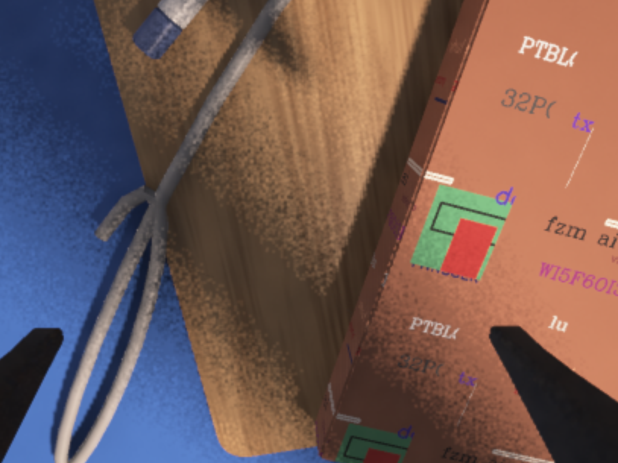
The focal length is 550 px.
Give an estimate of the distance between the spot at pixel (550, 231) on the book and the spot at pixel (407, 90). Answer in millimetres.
64 millimeters
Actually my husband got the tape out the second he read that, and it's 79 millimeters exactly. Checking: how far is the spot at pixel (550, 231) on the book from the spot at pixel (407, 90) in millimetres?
79 millimeters
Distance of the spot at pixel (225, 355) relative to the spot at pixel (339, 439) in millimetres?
65 millimeters
